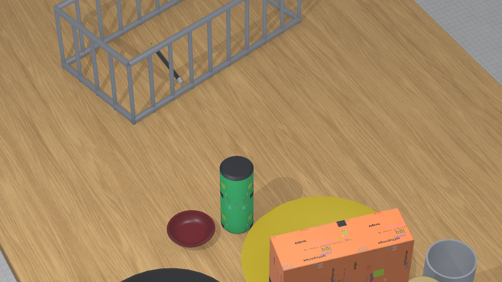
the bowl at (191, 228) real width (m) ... 0.08
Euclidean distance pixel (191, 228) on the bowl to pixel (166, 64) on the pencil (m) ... 0.4
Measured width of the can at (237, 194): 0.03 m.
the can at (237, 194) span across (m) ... 0.03
